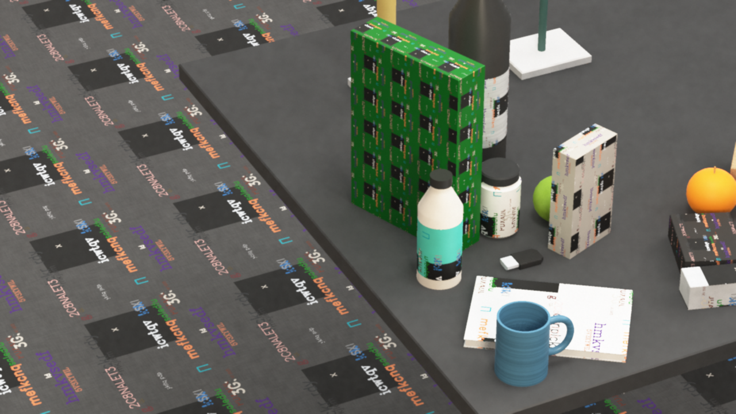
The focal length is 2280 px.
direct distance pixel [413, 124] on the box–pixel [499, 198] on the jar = 0.5 feet.
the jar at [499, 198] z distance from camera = 10.2 feet.
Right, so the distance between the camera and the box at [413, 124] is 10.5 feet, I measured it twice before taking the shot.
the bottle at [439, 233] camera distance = 10.3 feet.
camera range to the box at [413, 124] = 10.5 feet.
